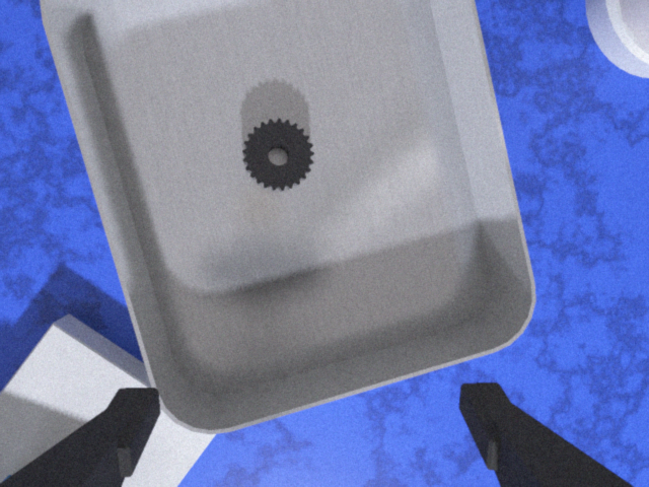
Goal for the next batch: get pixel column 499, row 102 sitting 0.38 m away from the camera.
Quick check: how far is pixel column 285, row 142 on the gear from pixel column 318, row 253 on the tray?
Somewhere around 0.065 m.
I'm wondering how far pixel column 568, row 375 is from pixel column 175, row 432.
They're about 0.235 m apart.
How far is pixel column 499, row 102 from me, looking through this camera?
I'd say 0.295 m.
